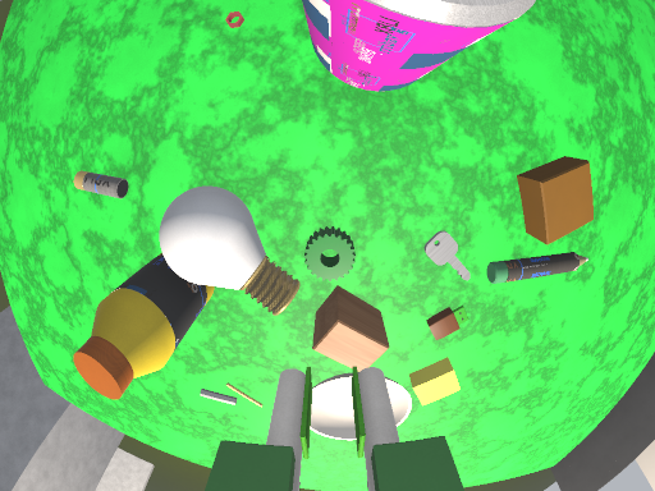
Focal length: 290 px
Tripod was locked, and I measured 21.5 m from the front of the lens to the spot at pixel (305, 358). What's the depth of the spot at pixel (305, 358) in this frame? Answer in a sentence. 21.5 m can't be right. It looks like about 21.5 centimeters.
